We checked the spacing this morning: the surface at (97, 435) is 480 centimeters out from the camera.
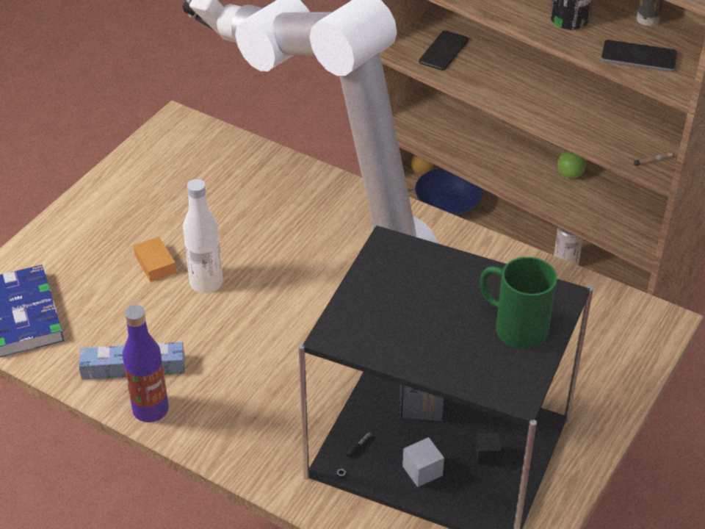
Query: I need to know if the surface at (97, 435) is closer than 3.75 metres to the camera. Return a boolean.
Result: false
